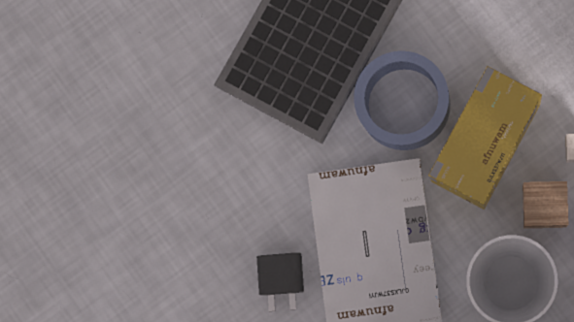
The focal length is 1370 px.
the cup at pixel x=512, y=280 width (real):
0.1 m
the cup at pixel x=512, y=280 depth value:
1.4 m
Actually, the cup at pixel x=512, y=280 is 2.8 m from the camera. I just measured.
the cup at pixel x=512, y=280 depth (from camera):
2.8 m
